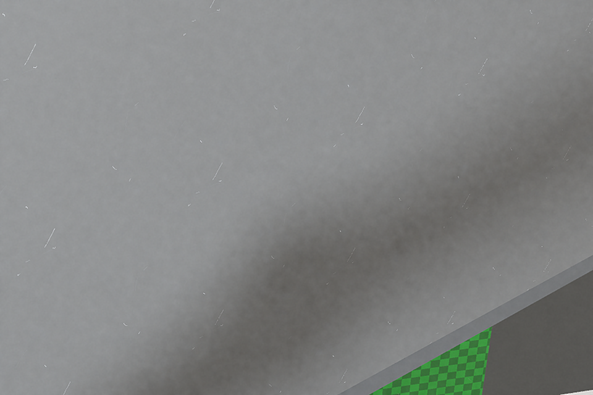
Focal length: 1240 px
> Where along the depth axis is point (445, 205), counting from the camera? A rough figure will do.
around 50 cm
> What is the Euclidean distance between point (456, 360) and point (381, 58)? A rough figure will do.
around 88 cm
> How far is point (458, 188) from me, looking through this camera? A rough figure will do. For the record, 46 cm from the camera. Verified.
46 cm
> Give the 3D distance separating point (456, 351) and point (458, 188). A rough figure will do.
around 73 cm
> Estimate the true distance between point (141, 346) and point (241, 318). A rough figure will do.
around 4 cm
